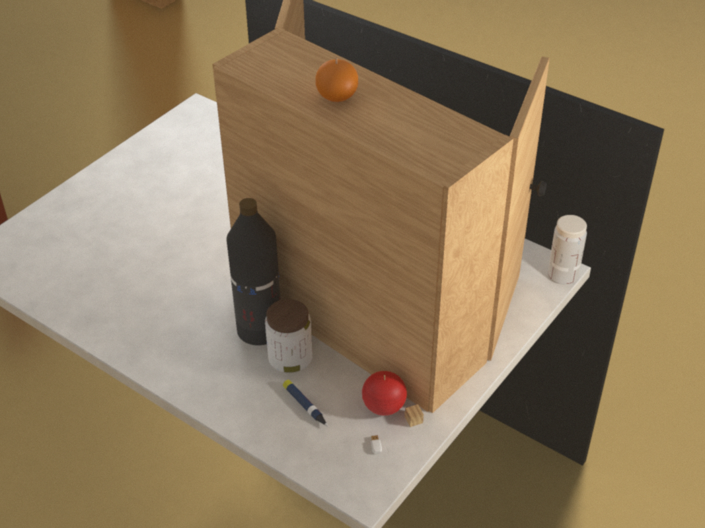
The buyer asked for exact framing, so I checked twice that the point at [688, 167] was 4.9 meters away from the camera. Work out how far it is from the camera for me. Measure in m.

4.9 meters

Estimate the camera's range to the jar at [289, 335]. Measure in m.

2.4 meters

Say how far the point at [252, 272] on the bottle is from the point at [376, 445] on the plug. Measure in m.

0.47 meters

